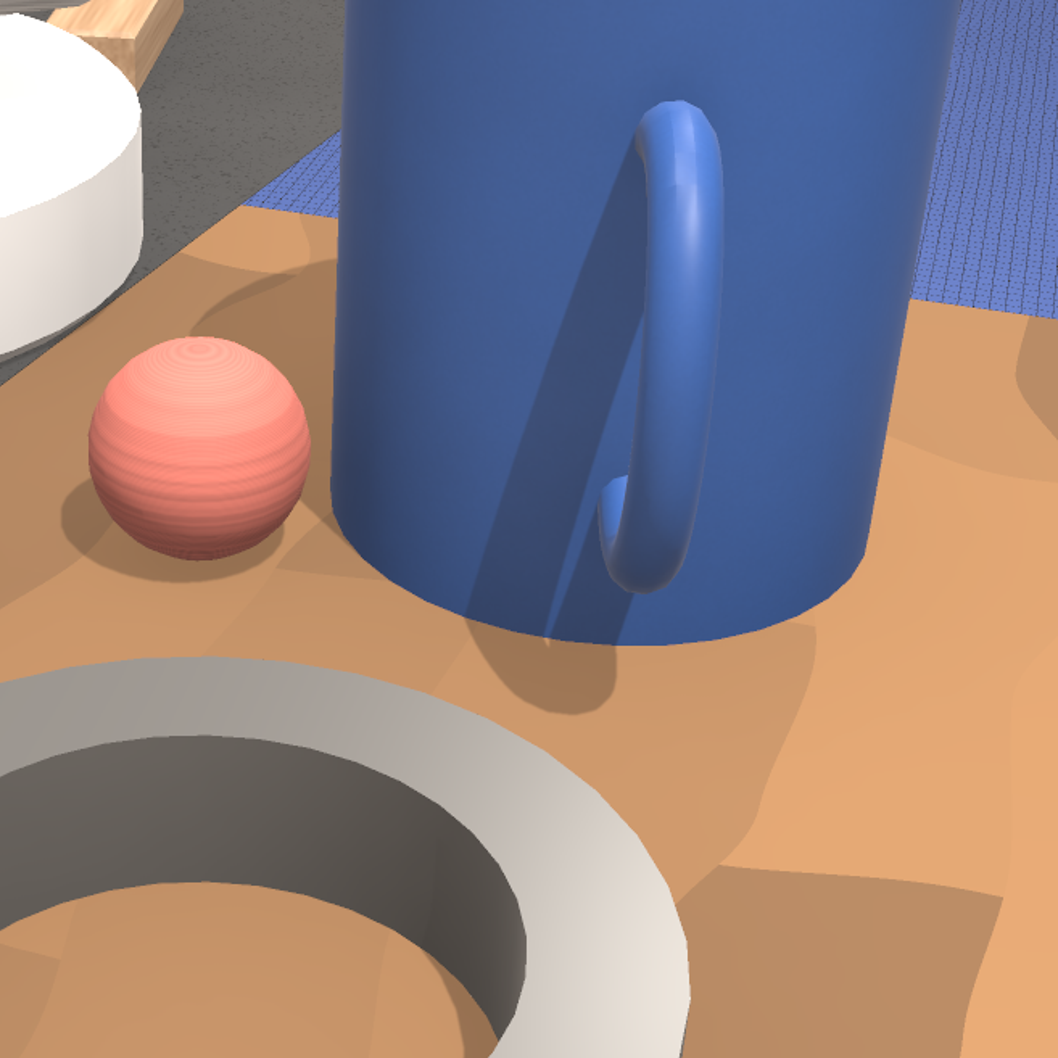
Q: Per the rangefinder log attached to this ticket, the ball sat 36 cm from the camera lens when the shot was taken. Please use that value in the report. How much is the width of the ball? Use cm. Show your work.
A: Depth = 36.0 cm (your figure)
Edge pixels: (89, 448), (309, 448)
Apparent span = 309 - 89 = 220 px
Focal length ≈ 2310 px
Actual span = depth * apparent span / focal length = 36.0 * 220 / 2310 = 3.4 cm
